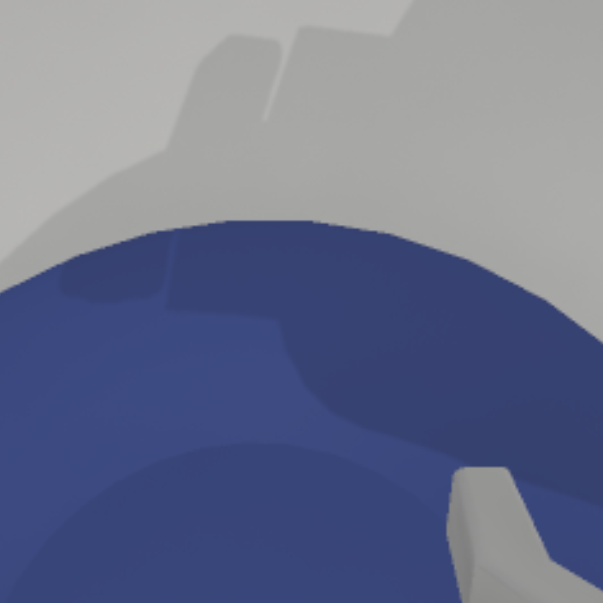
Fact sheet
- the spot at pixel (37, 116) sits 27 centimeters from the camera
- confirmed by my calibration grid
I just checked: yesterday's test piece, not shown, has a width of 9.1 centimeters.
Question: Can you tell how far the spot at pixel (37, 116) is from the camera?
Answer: 27 centimeters.

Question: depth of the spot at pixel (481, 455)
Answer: 20.7 centimeters.

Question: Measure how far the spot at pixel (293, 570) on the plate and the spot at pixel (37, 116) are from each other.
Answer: 13.5 centimeters.

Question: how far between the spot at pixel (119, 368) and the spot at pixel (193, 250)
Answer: 3 centimeters.

